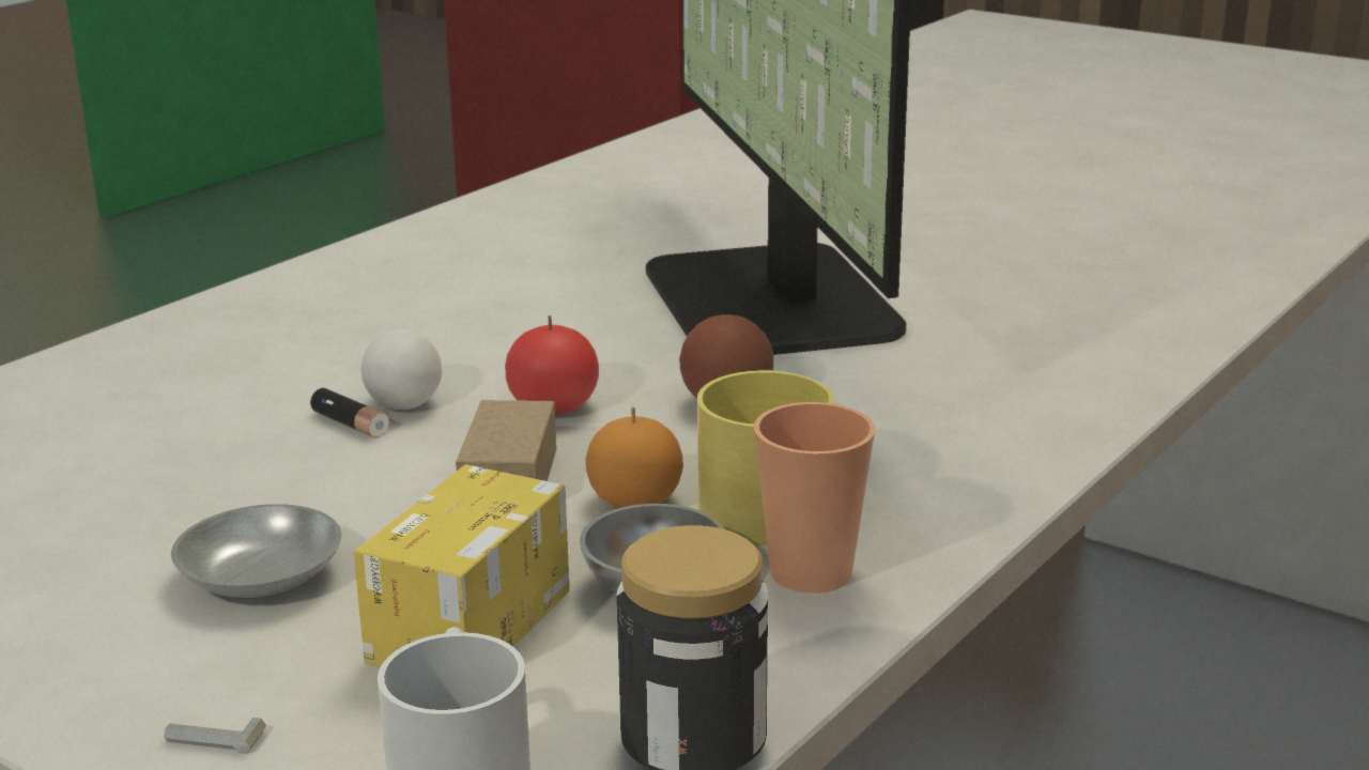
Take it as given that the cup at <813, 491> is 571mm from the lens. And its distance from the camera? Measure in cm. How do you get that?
Depth = 57.1 cm, as given
There's nothing to calculate: the depth is 57.1 cm.
